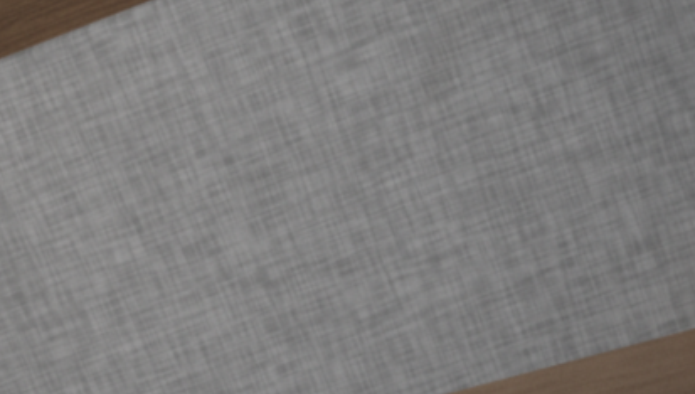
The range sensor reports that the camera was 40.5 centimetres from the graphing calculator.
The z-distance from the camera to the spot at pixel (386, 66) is 19.8 centimetres.
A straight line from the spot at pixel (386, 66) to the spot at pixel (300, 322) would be 8.2 centimetres long.
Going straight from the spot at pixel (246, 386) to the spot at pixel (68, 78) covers 10.6 centimetres.
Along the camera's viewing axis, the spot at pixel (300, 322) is 20.7 centimetres out.
